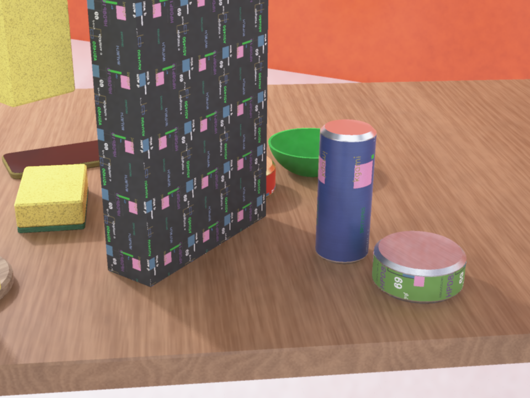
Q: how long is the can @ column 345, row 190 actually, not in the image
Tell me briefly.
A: Around 14 centimetres, longest side.
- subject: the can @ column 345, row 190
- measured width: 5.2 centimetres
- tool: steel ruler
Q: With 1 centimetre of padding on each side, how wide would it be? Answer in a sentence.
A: Going by the figure you gave, it's 7.2 centimetres.
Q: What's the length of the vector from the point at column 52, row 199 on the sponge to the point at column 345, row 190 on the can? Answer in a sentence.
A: I get 31.1 centimetres.
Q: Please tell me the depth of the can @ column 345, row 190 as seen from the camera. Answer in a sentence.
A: That's 77.1 centimetres.
